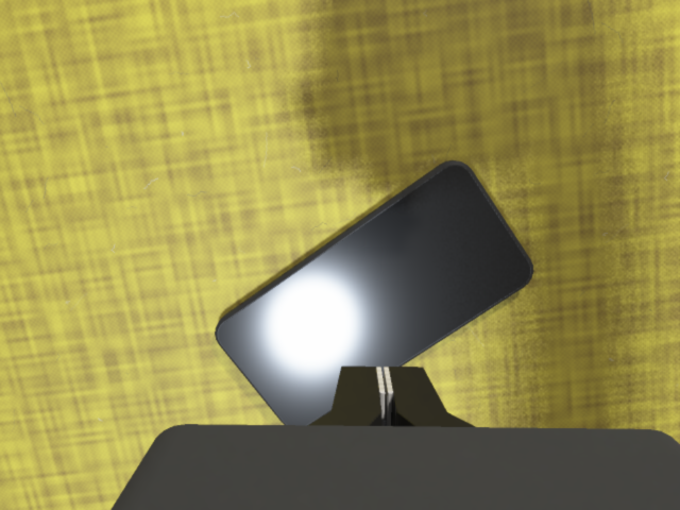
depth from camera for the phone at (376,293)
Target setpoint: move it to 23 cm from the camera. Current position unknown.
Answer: 24.8 cm
